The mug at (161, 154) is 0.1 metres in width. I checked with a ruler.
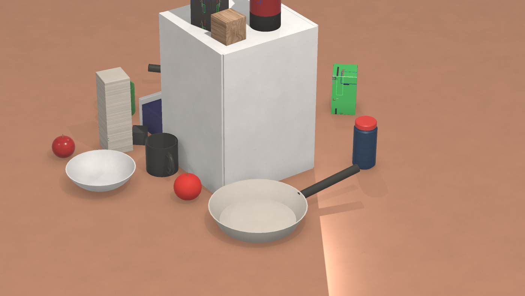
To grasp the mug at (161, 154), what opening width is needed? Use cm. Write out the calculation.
Actual span ≈ 10.0 cm, as given
No estimate is needed, so the answer is 10.0 cm.
